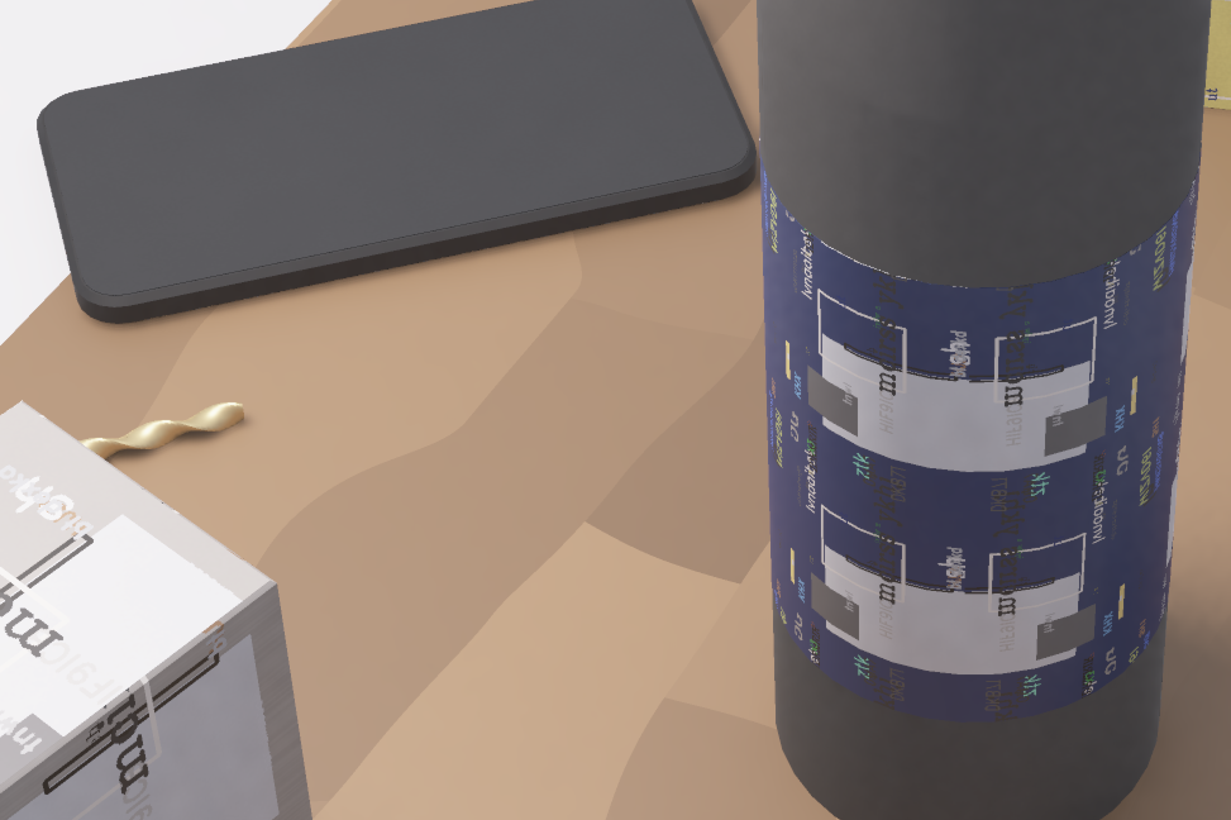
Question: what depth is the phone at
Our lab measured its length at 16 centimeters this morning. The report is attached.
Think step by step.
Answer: True size ≈ 16.0 cm (your figure)
Edge pixels: (57, 216), (726, 77)
Size in pixels = √((726 − 57)² + (216 − 77)²) = 683 px
Focal length ≈ 4030 px
Depth = focal length × true size ÷ size in pixels = 4030 × 16.0 ÷ 683 = 94.4 cm
